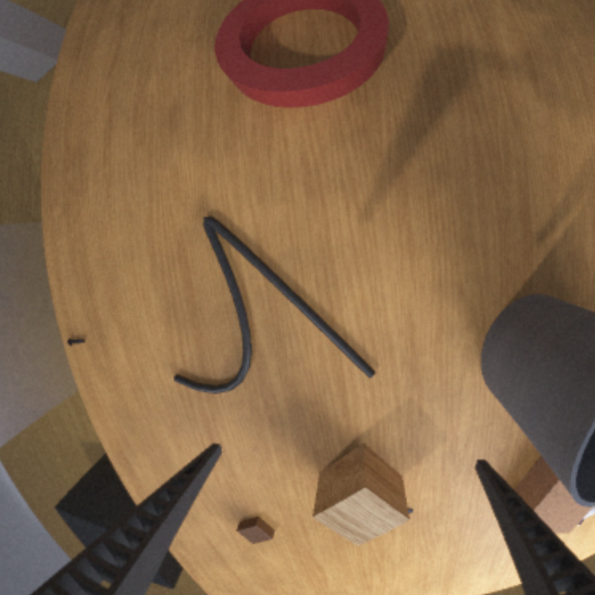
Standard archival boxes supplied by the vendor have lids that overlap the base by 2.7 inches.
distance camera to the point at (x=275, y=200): 7.4 inches
